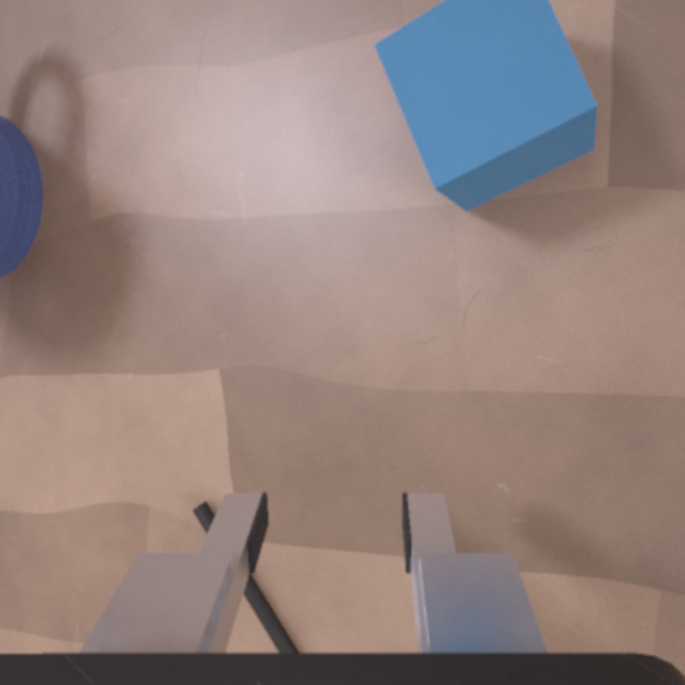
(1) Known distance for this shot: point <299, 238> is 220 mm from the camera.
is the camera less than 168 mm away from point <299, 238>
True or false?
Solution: False.
